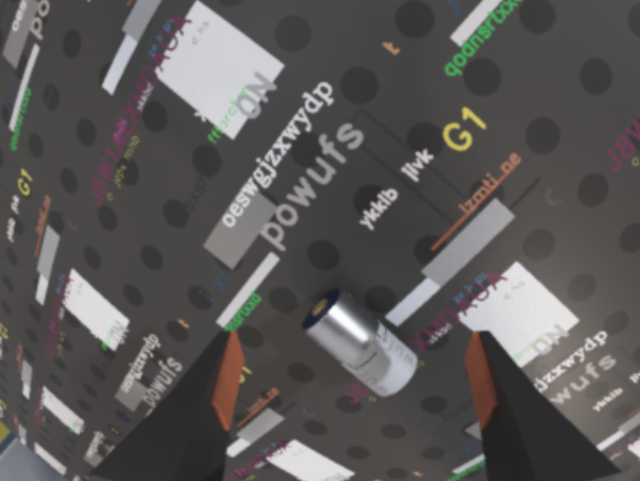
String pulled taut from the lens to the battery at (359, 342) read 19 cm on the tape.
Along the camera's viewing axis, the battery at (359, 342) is 19 cm out.
